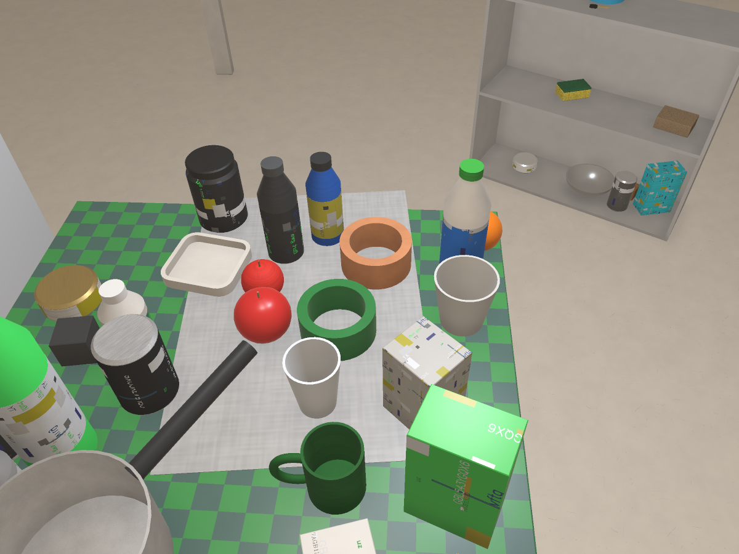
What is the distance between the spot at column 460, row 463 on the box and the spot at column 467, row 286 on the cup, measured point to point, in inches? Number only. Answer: 13.5
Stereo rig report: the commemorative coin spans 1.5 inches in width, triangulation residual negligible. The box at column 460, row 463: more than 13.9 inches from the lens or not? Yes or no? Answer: yes
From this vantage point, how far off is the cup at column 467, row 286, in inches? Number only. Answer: 33.6
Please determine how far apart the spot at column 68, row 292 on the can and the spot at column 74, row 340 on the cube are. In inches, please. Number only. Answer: 4
